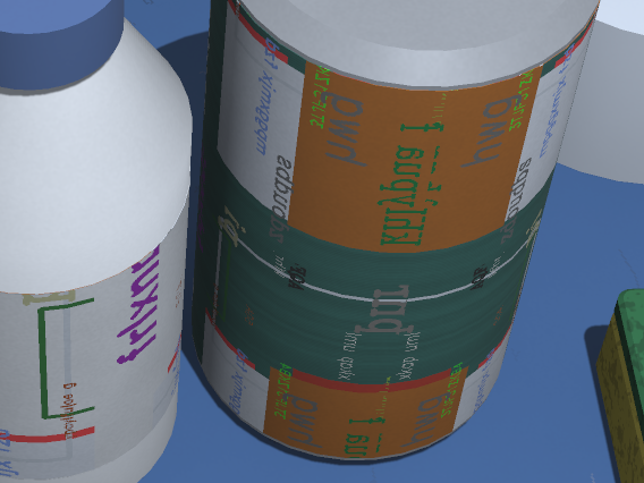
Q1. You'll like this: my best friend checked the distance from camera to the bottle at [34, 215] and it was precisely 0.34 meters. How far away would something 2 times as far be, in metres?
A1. It works out to 0.68 meters.

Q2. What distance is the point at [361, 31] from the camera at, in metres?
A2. The depth is 0.331 meters.

